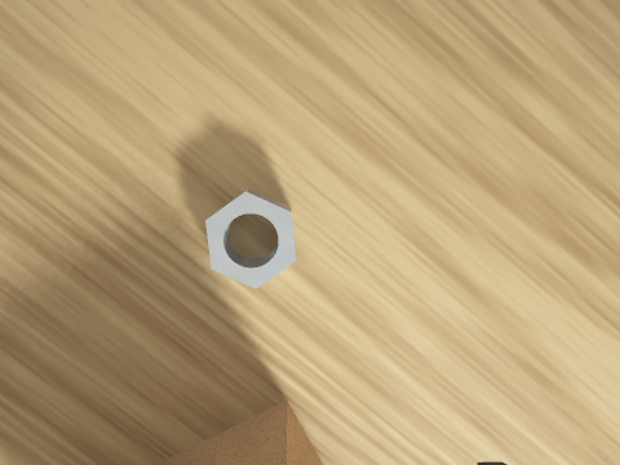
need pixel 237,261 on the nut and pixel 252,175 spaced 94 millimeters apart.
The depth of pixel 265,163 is 246 millimeters.
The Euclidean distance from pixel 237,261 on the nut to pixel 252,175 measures 43 millimeters.
